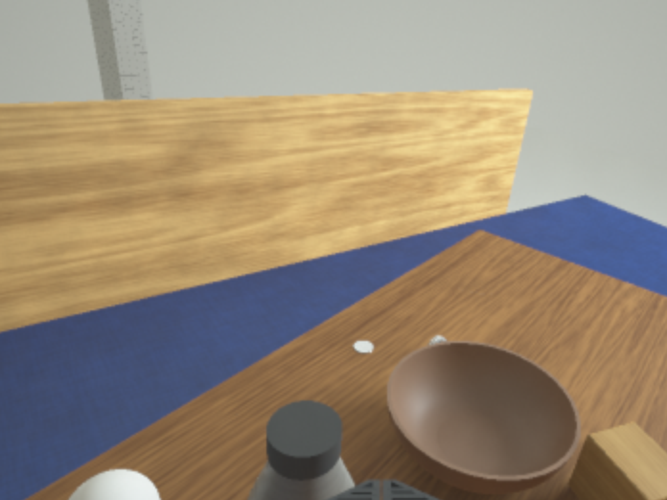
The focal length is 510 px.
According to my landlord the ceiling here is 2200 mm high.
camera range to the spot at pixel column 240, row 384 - 441 mm
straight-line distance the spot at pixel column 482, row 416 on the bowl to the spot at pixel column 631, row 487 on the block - 130 mm
